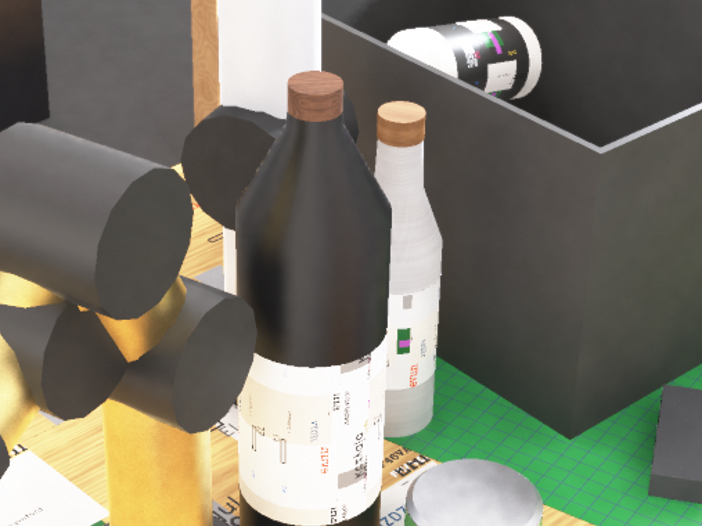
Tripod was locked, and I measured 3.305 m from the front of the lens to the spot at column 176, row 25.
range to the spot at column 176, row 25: 3.305 m.
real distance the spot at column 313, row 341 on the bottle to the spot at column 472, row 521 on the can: 0.138 m.
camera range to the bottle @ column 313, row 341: 0.794 m.
